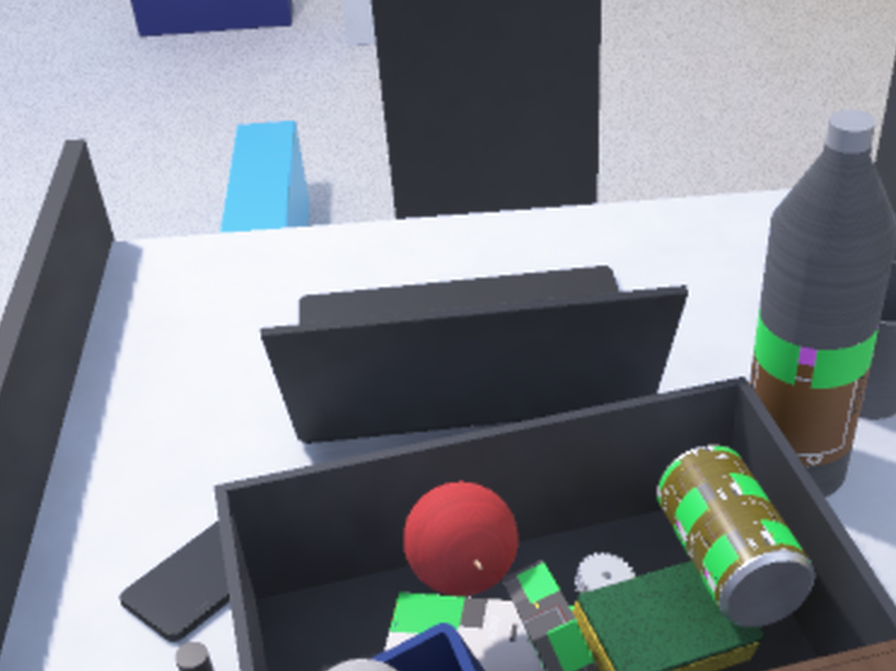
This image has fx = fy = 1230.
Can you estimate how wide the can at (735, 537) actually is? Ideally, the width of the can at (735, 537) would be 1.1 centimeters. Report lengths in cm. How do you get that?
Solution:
Depth ~ 81.2 cm
Edge pixels: (694, 562), (774, 509)
Apparent size = sqrt((774 - 694)**2 + (562 - 509)**2) = 96 px
Real size = depth * apparent size / focal length = 81.2 * 96 / 1230 = 6.3 cm
